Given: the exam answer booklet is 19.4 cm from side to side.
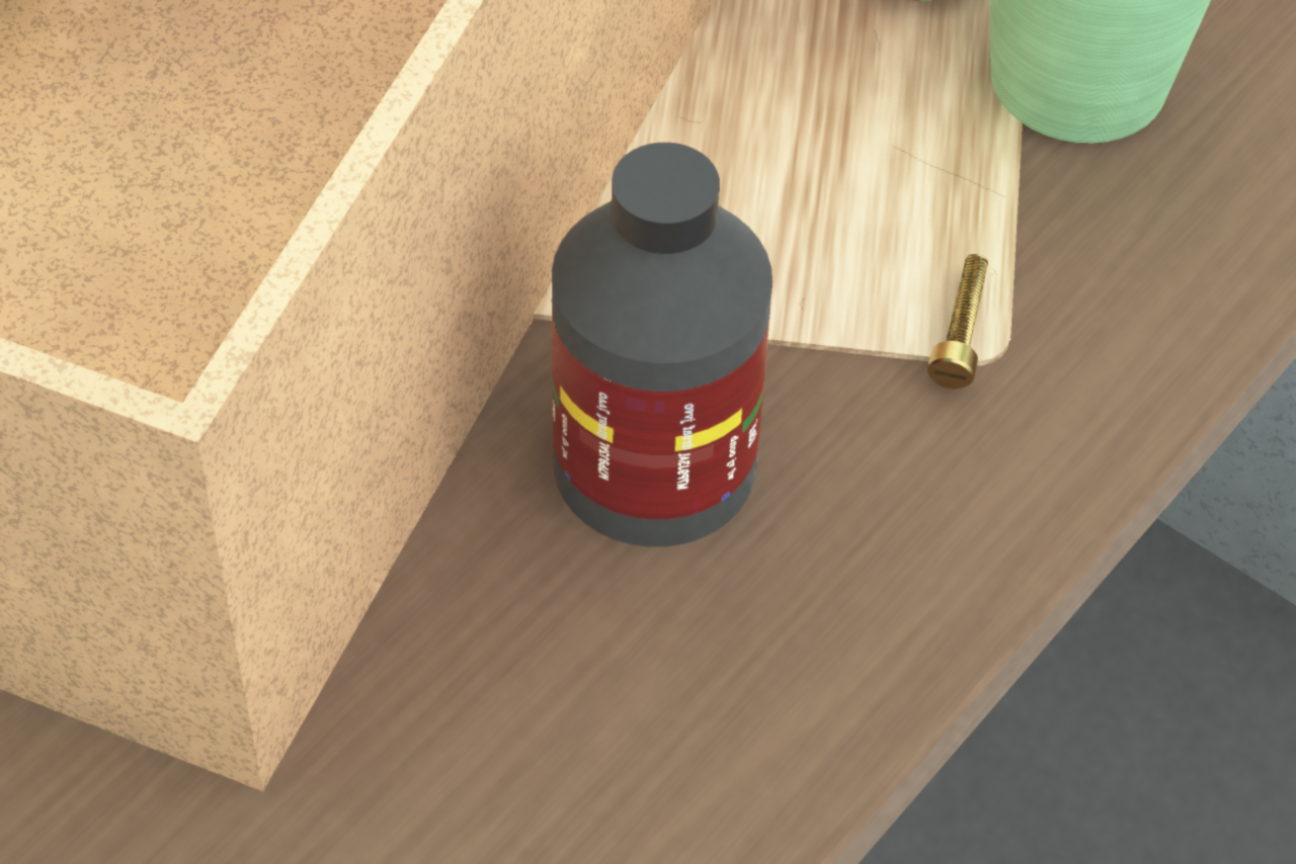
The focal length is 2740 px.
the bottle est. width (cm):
6.2
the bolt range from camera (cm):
87.1
